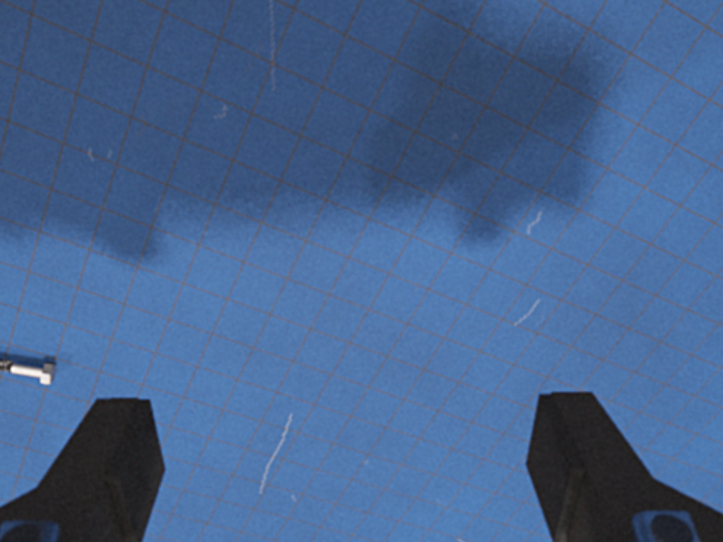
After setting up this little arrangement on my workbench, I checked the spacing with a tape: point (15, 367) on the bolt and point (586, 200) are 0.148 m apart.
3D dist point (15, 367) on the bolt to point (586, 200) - 0.148 m
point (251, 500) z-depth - 0.187 m
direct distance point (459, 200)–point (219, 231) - 0.057 m
